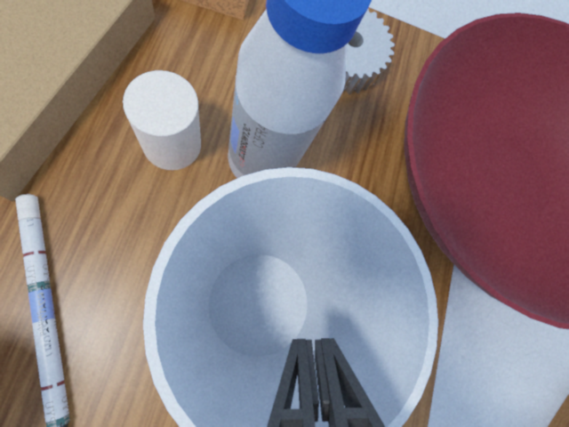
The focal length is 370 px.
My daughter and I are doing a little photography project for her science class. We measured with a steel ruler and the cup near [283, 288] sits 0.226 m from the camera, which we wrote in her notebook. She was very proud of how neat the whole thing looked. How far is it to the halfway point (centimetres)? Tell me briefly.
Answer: It works out to 11.3 centimetres.
